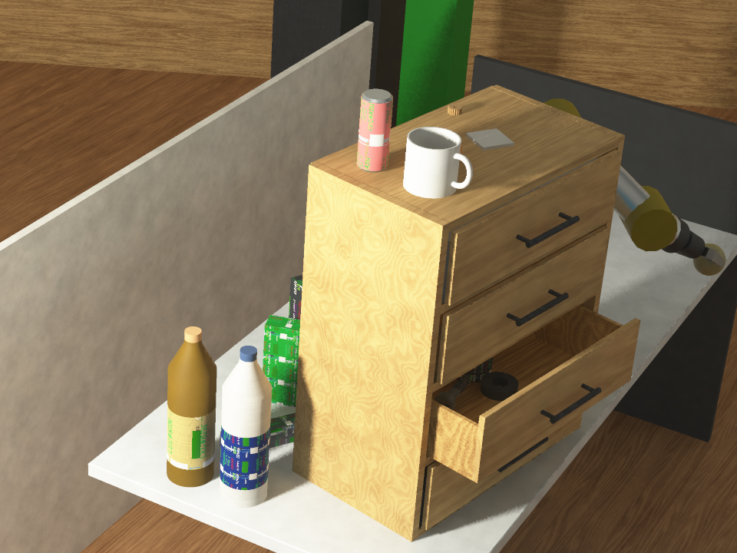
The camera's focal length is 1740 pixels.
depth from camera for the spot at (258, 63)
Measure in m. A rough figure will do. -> Approximately 6.3 metres
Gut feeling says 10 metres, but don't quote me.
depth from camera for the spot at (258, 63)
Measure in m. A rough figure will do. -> Approximately 6.3 metres
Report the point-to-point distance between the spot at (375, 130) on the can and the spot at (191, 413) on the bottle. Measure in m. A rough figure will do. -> Approximately 0.6 metres
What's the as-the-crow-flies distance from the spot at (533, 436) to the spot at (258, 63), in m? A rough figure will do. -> Approximately 3.5 metres
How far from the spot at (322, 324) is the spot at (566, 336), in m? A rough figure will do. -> Approximately 0.5 metres
